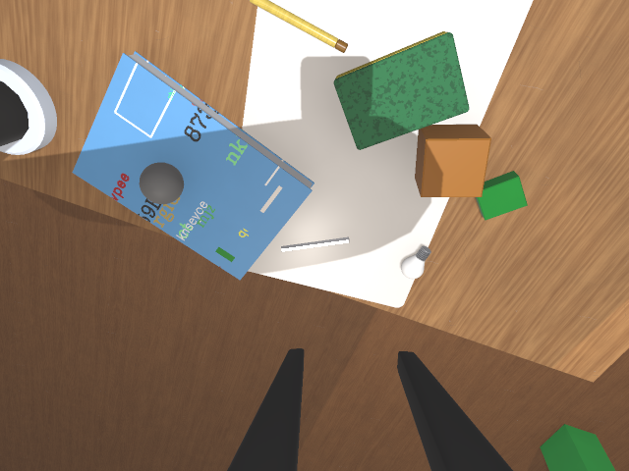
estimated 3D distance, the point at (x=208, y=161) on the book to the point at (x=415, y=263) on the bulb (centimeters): 23
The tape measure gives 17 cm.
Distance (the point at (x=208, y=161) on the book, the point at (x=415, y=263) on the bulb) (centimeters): 17
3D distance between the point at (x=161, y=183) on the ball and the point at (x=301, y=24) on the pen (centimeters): 13
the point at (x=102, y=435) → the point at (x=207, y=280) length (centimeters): 79
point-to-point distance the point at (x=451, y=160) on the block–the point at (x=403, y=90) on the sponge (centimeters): 5
